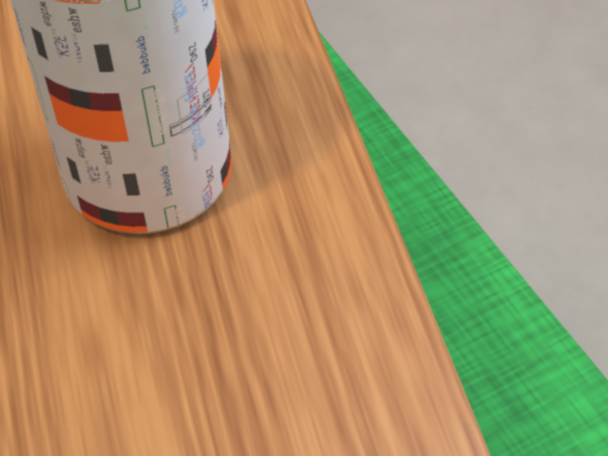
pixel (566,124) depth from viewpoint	176 centimeters
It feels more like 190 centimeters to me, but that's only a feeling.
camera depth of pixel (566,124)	176 centimeters
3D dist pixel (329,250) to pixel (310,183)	3 centimeters
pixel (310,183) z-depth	48 centimeters
